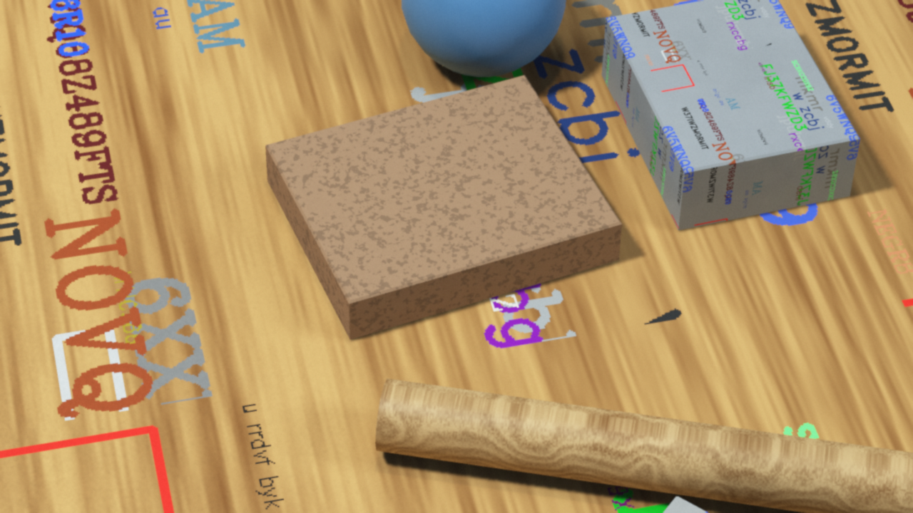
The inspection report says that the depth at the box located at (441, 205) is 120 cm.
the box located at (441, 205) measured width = 14.7 cm.
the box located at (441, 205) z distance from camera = 120 cm.
